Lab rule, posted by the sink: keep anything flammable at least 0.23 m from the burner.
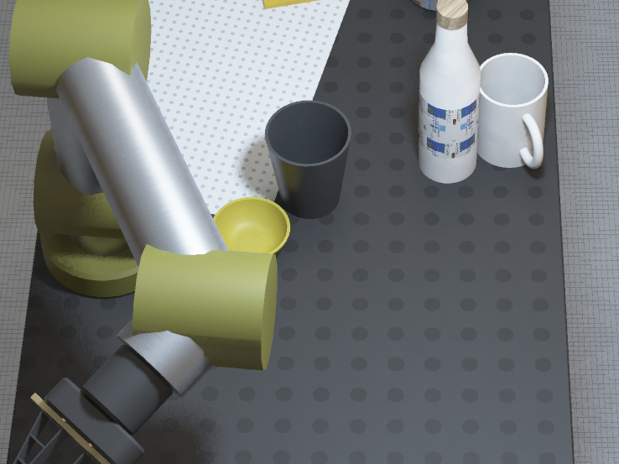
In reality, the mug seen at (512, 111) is 0.07 m wide.
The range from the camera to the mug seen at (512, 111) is 2.27 m.
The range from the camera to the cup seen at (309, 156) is 2.32 m.
